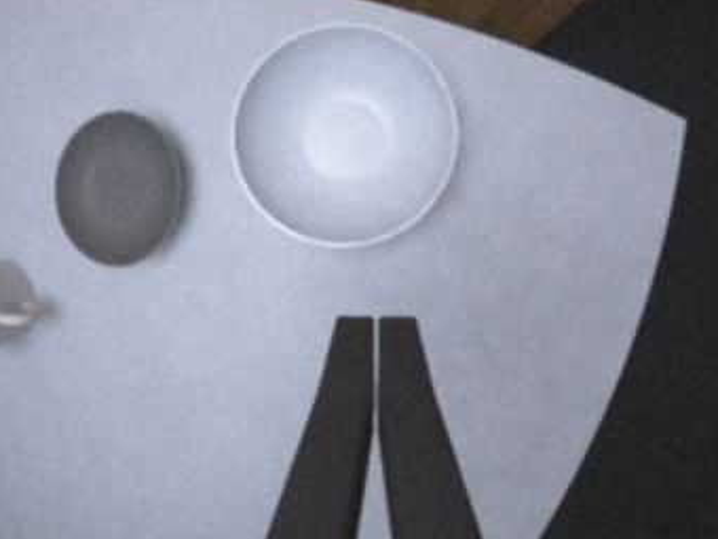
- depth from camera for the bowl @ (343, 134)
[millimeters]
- 335 mm
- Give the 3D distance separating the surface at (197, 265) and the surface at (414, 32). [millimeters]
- 265 mm
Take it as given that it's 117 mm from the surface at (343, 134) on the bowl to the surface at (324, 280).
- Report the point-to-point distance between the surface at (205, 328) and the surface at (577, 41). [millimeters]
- 1236 mm
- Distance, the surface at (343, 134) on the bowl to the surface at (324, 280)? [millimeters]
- 117 mm
